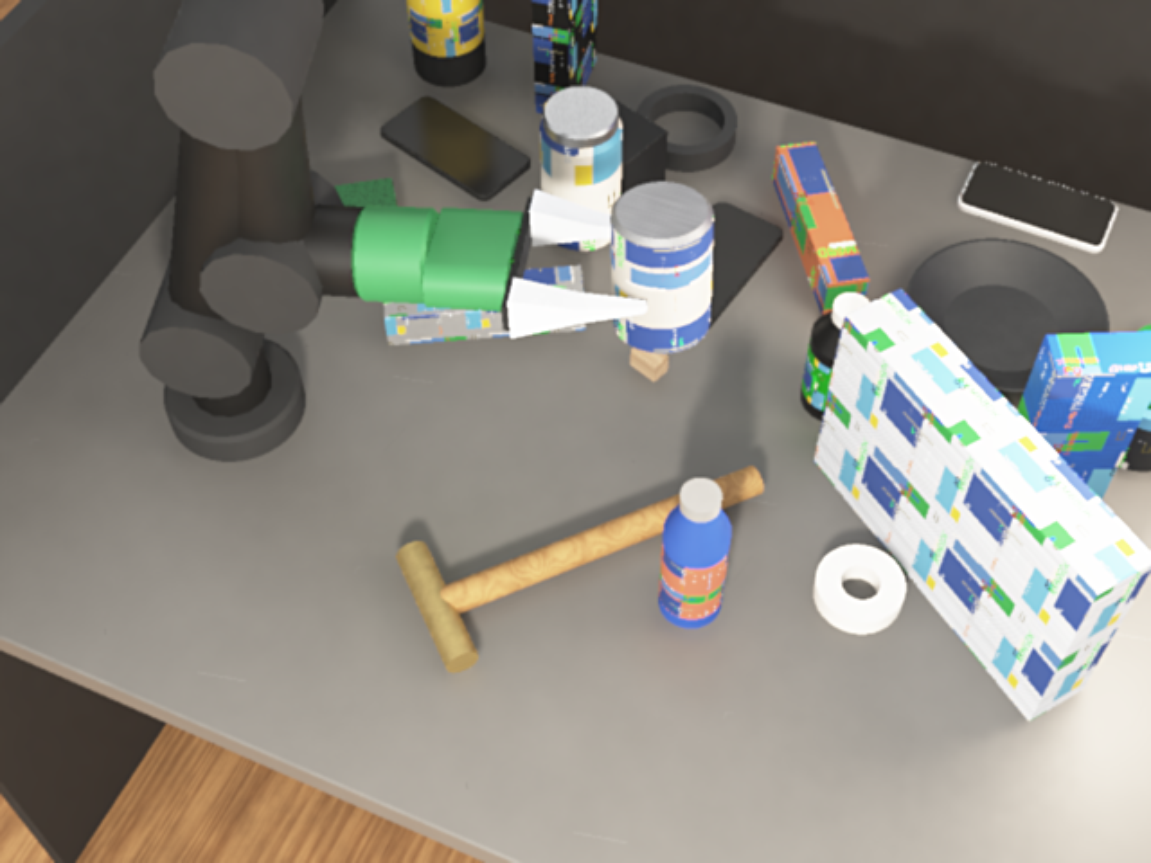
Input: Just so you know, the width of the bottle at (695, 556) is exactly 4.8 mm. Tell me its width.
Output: That 4.8 mm doesn't fit this picture. I'd estimate 4.8cm.
